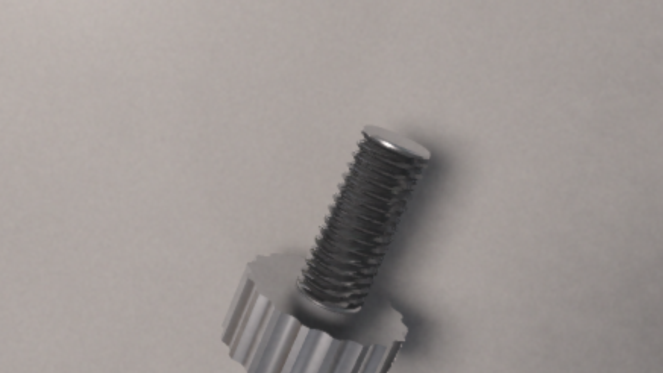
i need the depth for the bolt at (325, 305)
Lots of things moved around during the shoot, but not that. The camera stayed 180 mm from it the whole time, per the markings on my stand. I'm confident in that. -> Relative to the camera, the bolt at (325, 305) sits at a depth of 180 mm.
